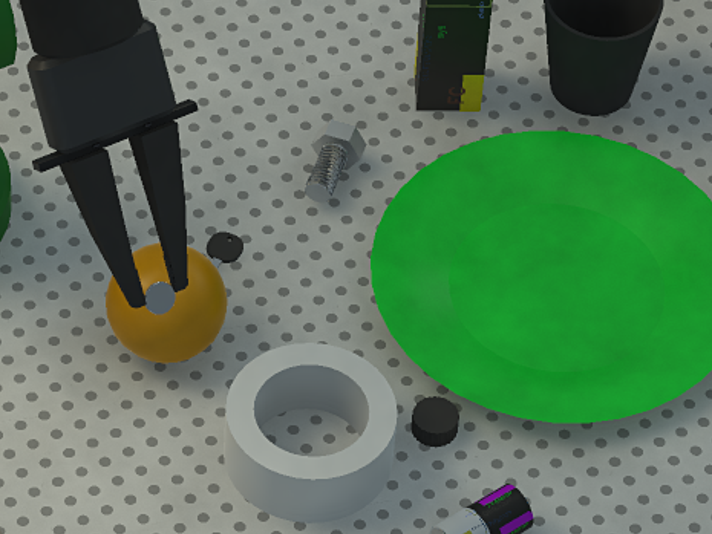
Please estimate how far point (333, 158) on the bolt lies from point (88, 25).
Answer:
0.59 m
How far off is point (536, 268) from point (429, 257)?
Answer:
0.07 m
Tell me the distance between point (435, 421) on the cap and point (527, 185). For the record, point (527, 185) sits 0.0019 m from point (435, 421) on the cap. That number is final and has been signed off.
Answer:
I think there's been a mix-up: it looks like 0.22 m, not 0.0019 m.
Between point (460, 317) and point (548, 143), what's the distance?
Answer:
0.16 m
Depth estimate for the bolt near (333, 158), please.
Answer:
3.17 m
